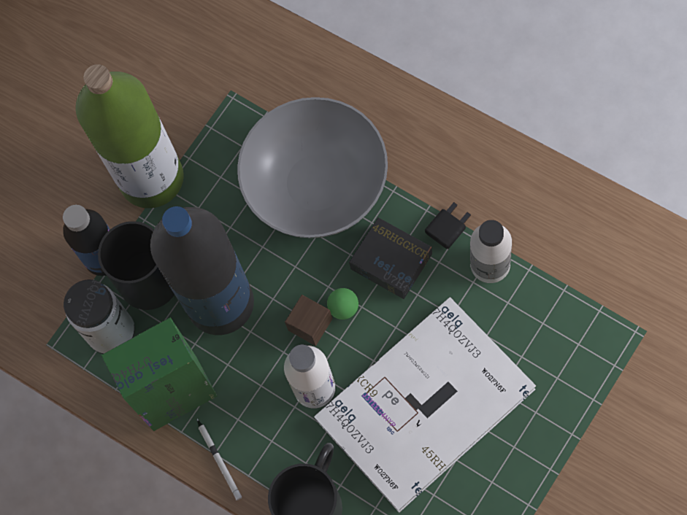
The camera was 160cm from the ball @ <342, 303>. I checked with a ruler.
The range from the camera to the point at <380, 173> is 164cm.
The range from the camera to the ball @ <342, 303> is 160cm.
